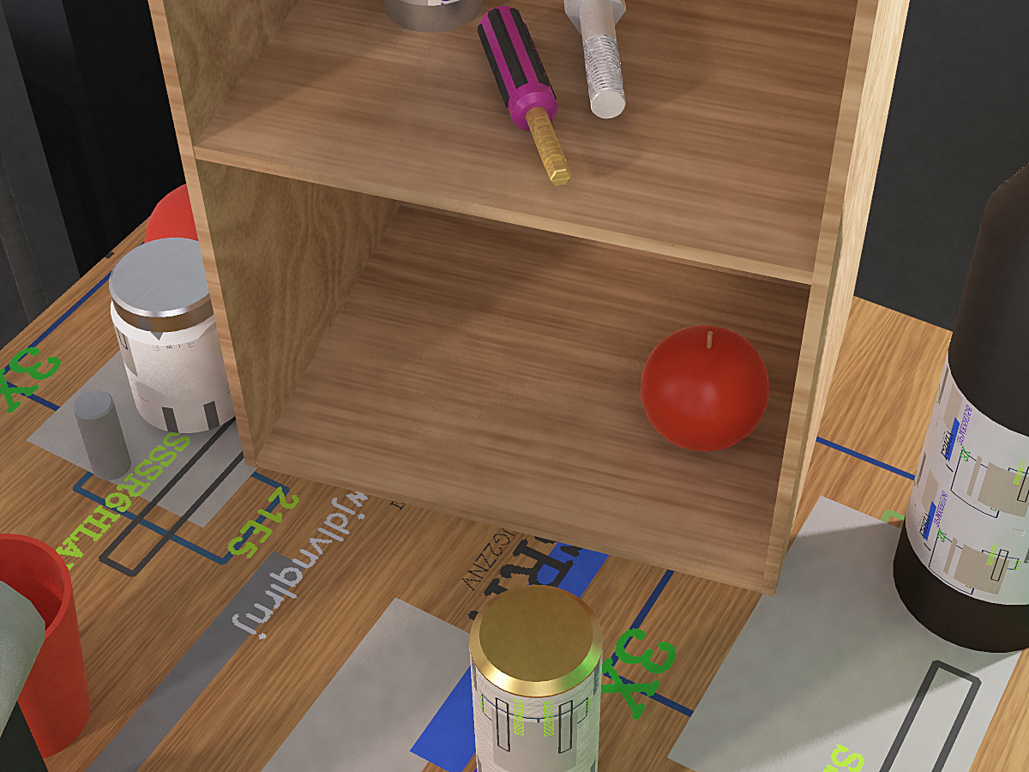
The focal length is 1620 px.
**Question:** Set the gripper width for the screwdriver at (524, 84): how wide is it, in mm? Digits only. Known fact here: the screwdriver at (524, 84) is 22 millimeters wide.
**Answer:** 22

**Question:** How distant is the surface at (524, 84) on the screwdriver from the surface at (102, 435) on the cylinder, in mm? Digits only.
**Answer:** 306

